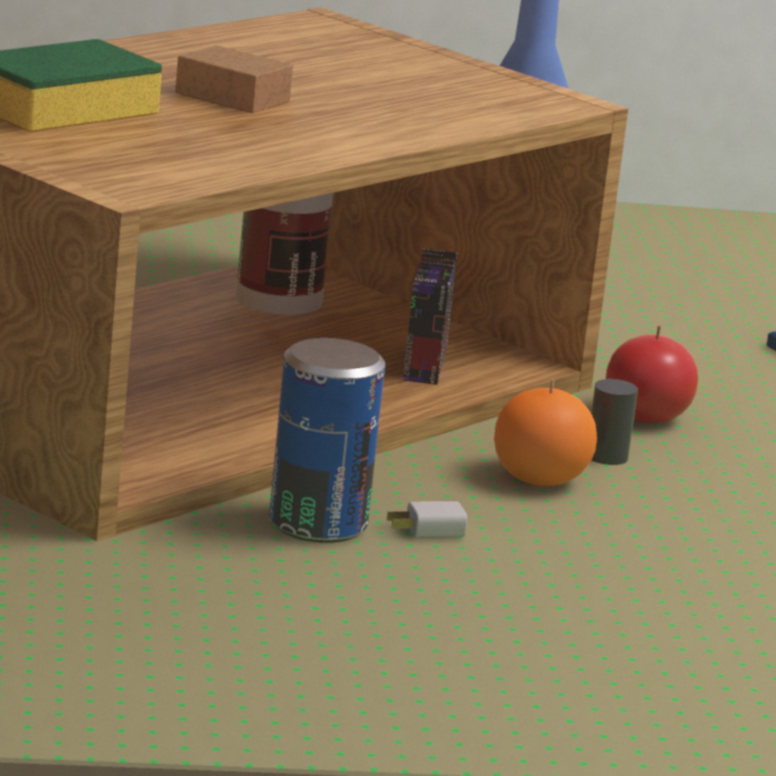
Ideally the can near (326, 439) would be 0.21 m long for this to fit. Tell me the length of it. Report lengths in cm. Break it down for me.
Depth ≈ 200.7 cm
Opposite edges: (317, 541), (336, 339)
Apparent span = sqrt((336 - 317)^2 + (541 - 339)^2) = 203 px
Focal length ≈ 3060 px
Physical span = depth * apparent span / focal length = 200.7 * 203 / 3060 = 13.3 cm
